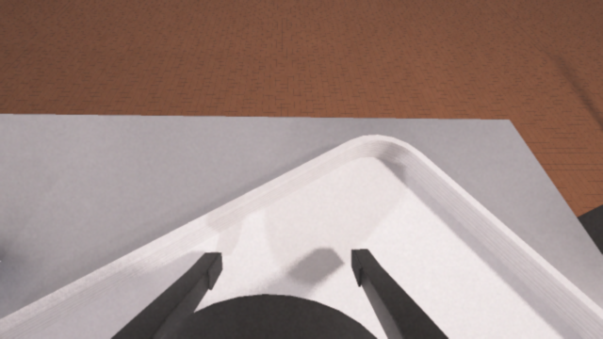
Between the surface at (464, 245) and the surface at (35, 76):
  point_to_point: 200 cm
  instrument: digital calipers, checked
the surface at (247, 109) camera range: 134.7 cm.
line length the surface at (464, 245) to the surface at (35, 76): 200 cm.
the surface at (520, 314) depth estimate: 16.2 cm.
